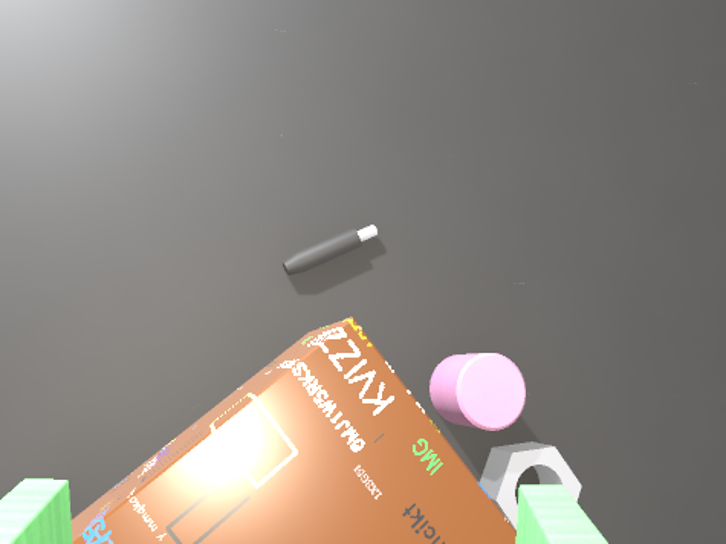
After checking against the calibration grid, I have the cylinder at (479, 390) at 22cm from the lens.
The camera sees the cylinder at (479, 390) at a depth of 22cm.
